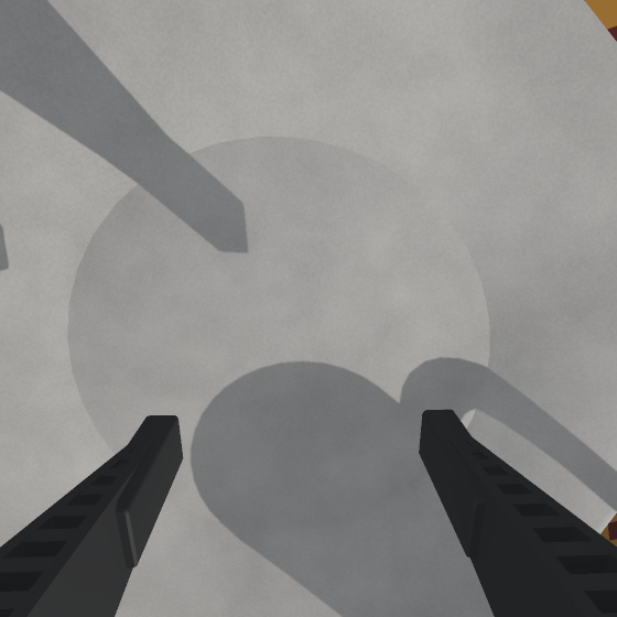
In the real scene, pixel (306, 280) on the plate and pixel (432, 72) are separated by 7 centimetres, point to point.
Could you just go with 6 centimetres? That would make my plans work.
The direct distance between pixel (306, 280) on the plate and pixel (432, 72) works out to 7 centimetres.
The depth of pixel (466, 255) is 13 centimetres.
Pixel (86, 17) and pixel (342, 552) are 20 centimetres apart.
